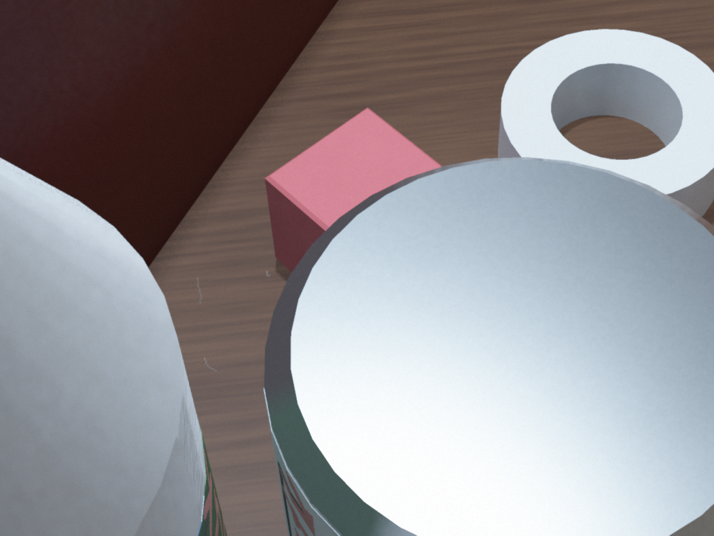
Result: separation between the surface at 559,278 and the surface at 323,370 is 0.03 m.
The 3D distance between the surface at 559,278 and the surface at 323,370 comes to 0.03 m.
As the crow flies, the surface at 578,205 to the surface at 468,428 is 0.034 m.
